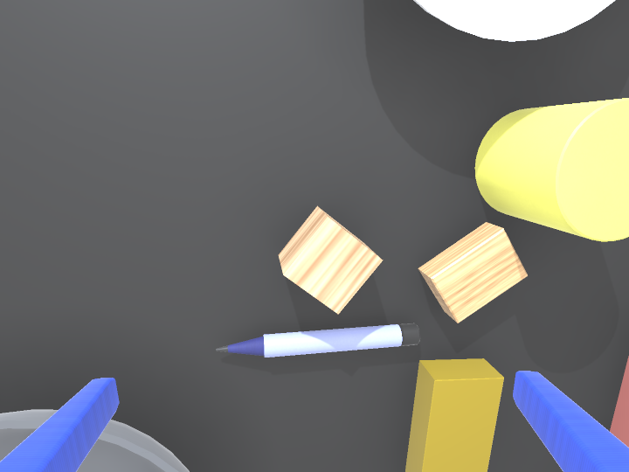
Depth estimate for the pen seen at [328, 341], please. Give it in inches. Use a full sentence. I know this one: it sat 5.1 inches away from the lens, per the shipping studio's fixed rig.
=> Seen from the camera, the pen seen at [328, 341] lies at a depth of 5.1 inches.
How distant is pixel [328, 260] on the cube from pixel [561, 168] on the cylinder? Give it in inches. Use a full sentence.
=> Taking depth into account, pixel [561, 168] on the cylinder and pixel [328, 260] on the cube are 2.4 inches apart.
